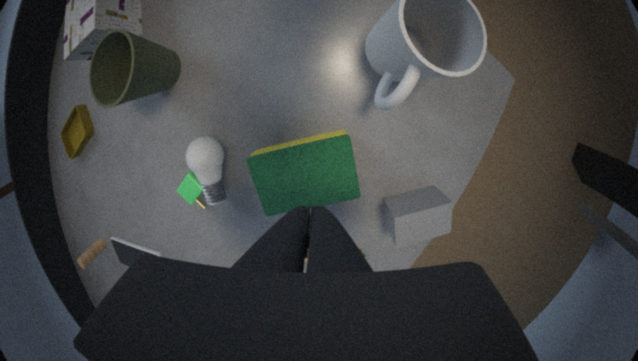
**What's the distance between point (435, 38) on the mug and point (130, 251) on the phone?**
54.9 cm

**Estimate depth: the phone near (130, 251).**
29.6 cm

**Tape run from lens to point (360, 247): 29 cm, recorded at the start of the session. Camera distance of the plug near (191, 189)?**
24 cm

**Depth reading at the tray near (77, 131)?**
21.6 cm

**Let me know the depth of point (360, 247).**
29 cm

